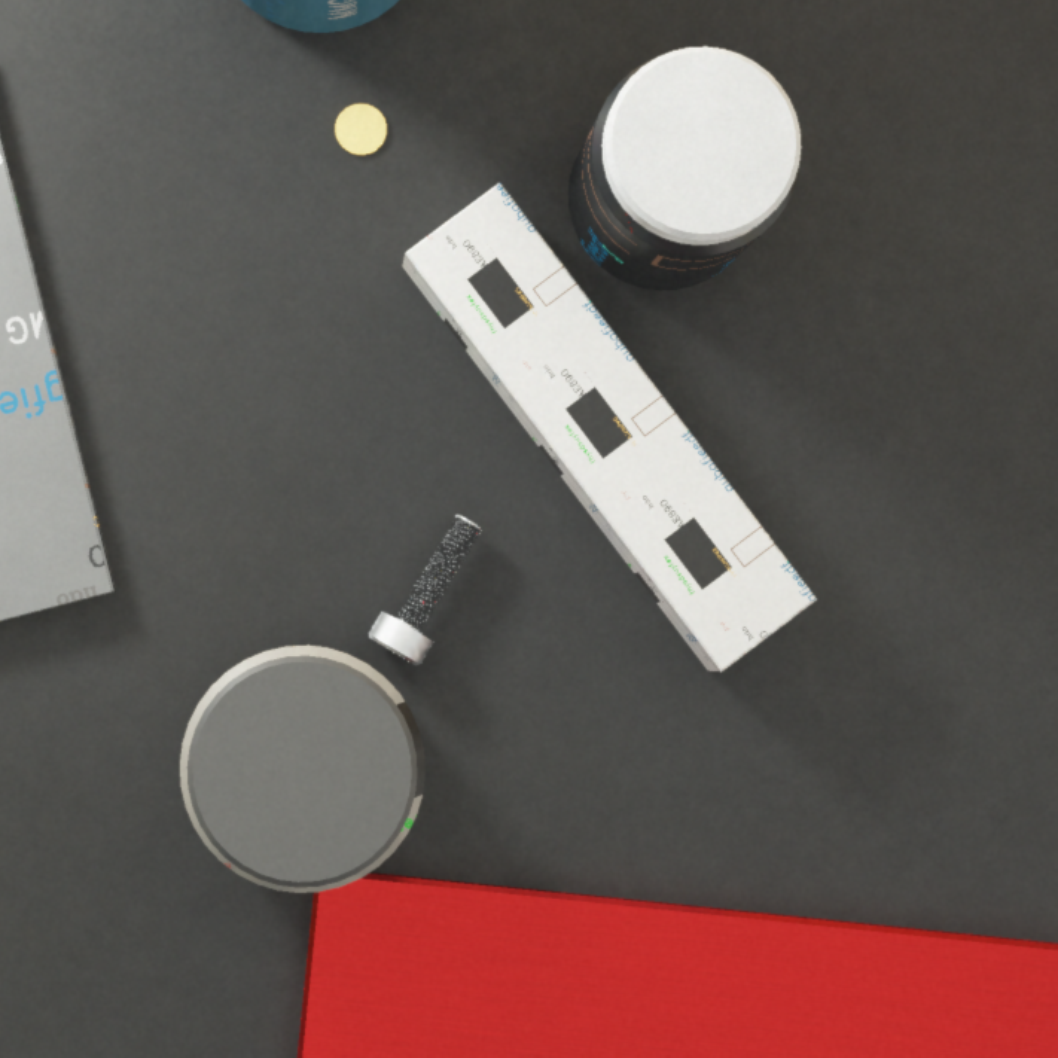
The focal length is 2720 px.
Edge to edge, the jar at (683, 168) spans 7 centimetres.
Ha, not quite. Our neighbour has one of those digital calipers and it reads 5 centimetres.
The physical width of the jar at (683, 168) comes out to 5 centimetres.
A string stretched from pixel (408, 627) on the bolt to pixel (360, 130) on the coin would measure 13.9 centimetres.
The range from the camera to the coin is 75.7 centimetres.
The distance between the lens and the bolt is 73.1 centimetres.
